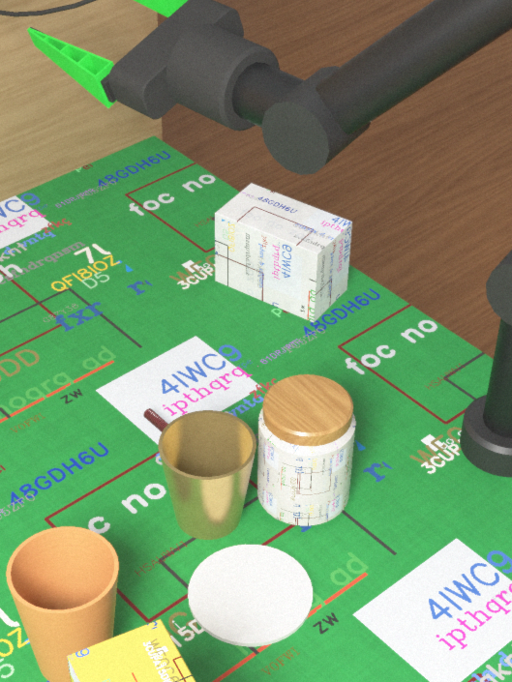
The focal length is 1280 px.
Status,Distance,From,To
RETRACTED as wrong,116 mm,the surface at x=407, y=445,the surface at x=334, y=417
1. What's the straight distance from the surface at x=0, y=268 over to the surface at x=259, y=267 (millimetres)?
274
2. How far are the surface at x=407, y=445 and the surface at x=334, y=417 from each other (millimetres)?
153
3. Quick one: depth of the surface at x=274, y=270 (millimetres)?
1255
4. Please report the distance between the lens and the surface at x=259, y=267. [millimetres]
1264
